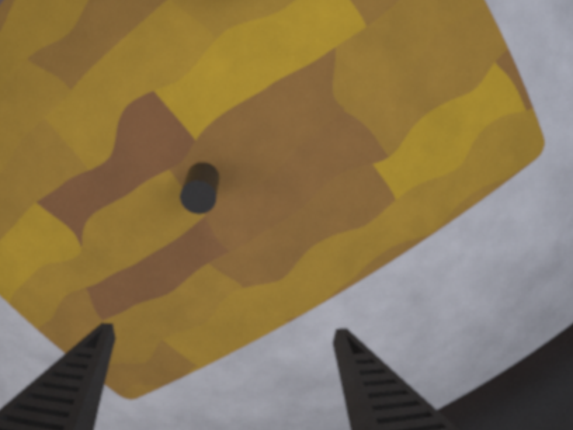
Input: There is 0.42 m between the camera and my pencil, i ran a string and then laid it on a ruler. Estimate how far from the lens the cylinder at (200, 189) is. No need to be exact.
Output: 0.3 m
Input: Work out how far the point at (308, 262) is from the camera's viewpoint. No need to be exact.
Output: 0.38 m
